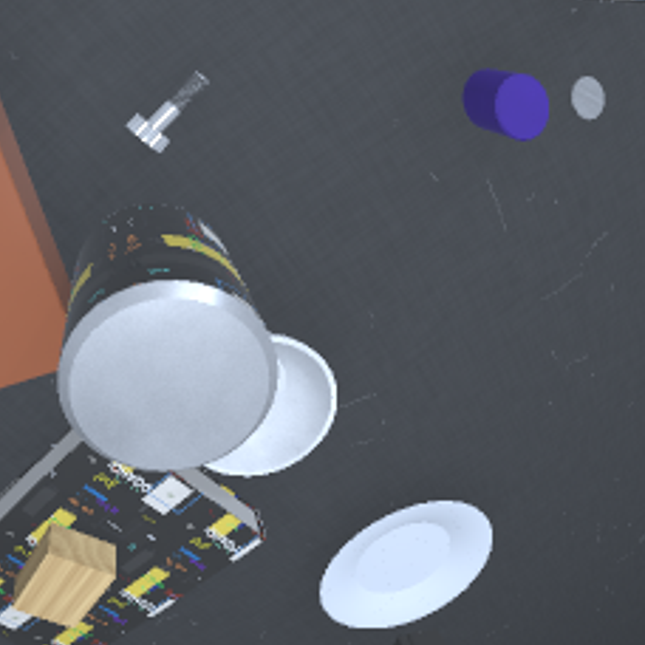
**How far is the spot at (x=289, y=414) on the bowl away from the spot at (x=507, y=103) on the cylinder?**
A straight line from the spot at (x=289, y=414) on the bowl to the spot at (x=507, y=103) on the cylinder would be 20cm long.

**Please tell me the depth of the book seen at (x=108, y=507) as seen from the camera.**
The distance from the camera to the book seen at (x=108, y=507) is 30cm.

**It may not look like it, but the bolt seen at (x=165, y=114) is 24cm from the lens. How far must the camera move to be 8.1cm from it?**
That would be 15.9cm.

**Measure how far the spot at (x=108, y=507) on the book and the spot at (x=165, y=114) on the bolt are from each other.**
The Euclidean distance from the spot at (x=108, y=507) on the book to the spot at (x=165, y=114) on the bolt measures 21cm.

